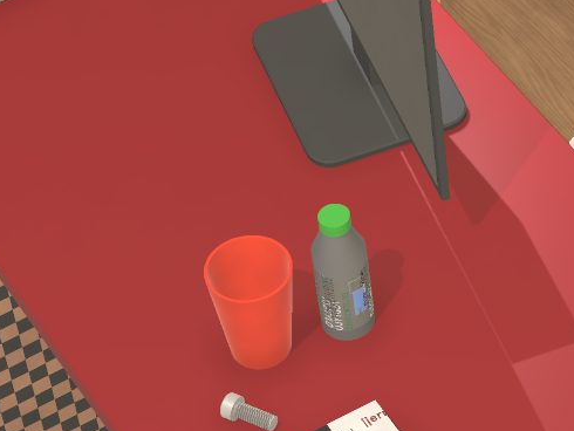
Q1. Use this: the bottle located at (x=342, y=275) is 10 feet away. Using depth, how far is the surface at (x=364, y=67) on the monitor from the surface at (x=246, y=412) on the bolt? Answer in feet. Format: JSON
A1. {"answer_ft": 1.5}

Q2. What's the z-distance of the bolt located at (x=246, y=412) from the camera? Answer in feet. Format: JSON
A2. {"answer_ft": 10}

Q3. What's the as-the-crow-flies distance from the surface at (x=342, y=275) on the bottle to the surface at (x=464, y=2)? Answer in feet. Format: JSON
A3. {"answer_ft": 5.7}

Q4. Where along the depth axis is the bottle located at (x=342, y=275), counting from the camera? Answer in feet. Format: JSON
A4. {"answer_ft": 10}

